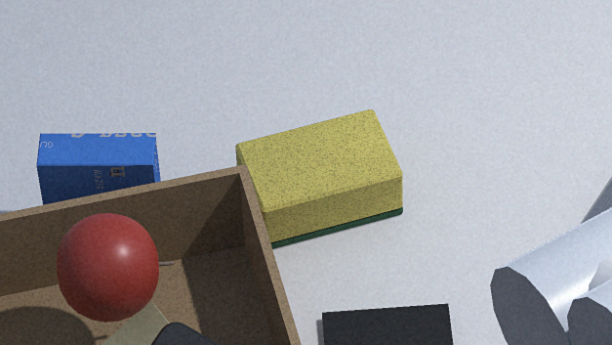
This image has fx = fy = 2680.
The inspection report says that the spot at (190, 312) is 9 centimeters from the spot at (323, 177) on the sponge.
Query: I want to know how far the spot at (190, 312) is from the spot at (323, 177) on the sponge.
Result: 9 centimeters
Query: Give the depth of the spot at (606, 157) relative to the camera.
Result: ~132 centimeters
